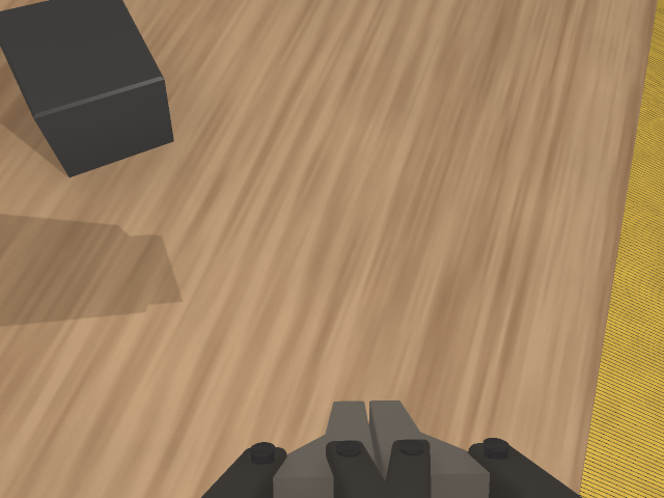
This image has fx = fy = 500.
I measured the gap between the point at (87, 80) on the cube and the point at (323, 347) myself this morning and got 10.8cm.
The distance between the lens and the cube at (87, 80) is 14.2cm.
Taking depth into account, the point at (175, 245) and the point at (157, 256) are 0.7cm apart.
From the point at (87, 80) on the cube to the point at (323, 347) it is 10.8cm.
